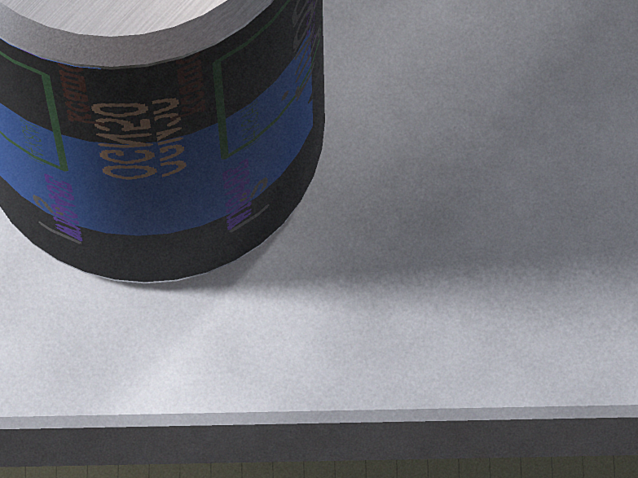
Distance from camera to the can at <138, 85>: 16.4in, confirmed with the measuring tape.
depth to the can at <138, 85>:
16.4in
